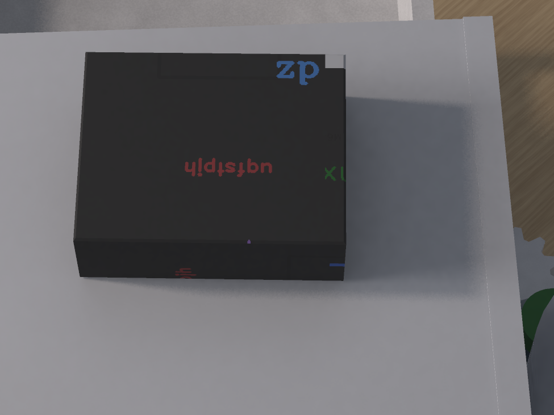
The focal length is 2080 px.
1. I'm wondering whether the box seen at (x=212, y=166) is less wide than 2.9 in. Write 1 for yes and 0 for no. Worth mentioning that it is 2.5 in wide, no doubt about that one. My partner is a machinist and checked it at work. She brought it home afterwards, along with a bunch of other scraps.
1
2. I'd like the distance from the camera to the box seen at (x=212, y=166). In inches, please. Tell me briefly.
It's 19.4 in away.
